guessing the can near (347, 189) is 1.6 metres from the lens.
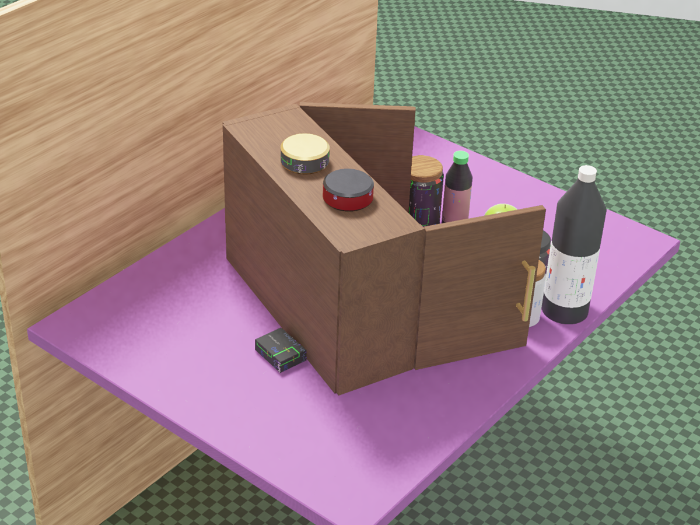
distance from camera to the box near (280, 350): 2.3 metres
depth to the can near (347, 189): 2.2 metres
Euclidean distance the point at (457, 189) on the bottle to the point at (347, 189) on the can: 0.5 metres
